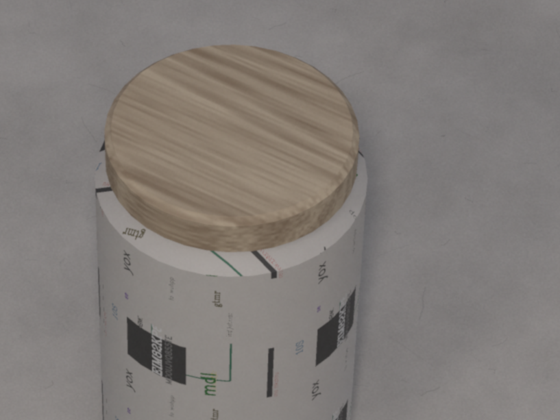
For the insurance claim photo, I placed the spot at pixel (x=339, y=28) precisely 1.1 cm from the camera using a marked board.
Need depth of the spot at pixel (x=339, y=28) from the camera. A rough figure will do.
It looks closer to 1.07 m, so I'd double-check that 1.1 cm.
